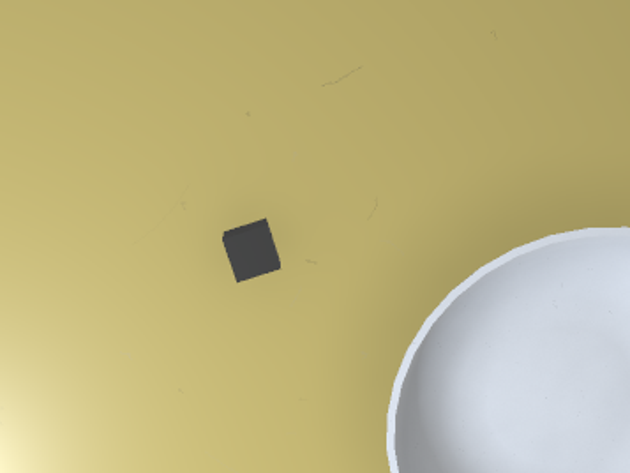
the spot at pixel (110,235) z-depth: 346 millimetres.
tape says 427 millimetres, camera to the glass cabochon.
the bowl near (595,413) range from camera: 368 millimetres.
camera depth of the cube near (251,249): 332 millimetres.
